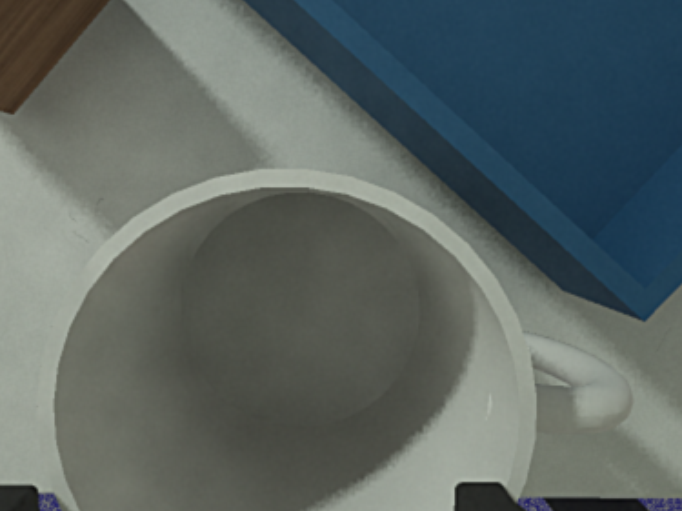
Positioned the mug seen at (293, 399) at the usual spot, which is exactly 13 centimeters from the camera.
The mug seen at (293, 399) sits 13 centimeters from the camera.
